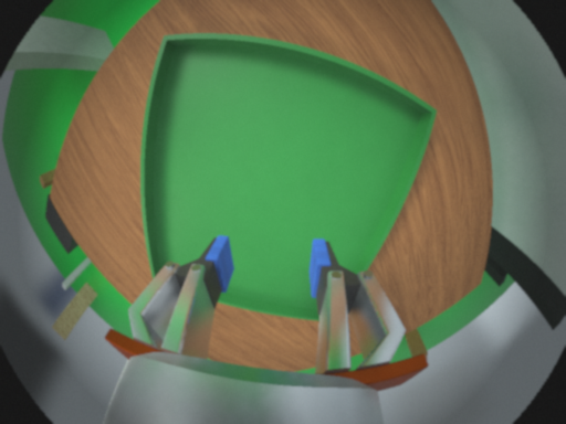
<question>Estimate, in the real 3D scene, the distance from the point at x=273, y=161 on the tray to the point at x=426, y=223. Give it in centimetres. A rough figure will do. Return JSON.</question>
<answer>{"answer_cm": 21}</answer>
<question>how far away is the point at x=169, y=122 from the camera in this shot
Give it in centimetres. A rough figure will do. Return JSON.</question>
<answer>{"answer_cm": 16}</answer>
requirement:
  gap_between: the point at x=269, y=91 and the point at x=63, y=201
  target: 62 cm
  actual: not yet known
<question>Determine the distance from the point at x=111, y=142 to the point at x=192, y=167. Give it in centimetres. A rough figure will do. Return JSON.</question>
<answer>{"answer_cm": 13}</answer>
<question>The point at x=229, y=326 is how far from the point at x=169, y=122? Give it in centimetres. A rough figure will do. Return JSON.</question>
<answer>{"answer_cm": 34}</answer>
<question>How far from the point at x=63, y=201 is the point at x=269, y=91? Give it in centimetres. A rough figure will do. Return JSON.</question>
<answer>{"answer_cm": 43}</answer>
